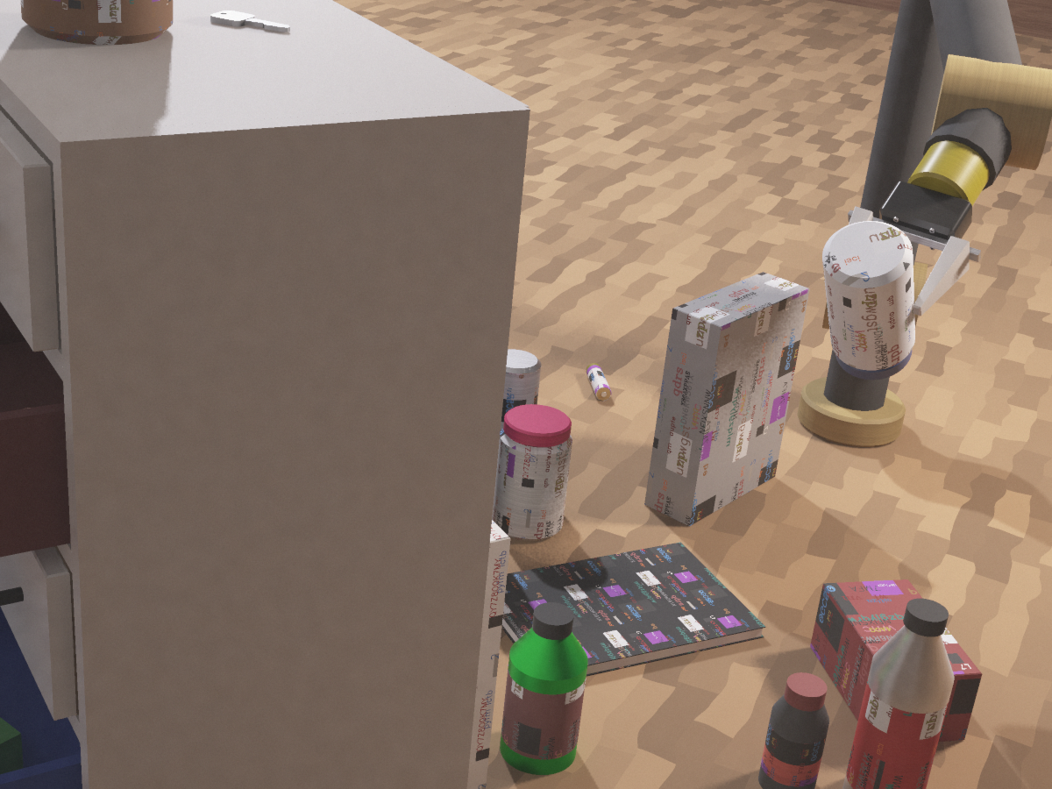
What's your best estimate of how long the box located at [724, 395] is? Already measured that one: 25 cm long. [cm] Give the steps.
Physical size ≈ 25.0 cm (from the question)
So the length is 25.0 cm.
